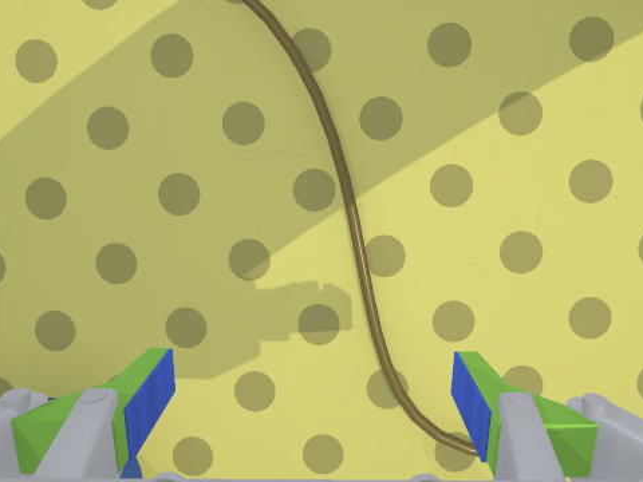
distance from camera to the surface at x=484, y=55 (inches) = 8.4
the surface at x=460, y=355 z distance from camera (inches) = 4.4
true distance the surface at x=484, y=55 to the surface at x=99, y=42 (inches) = 7.3
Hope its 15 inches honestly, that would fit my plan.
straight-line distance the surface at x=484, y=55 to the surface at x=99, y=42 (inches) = 7.3
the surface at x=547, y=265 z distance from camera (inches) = 8.5
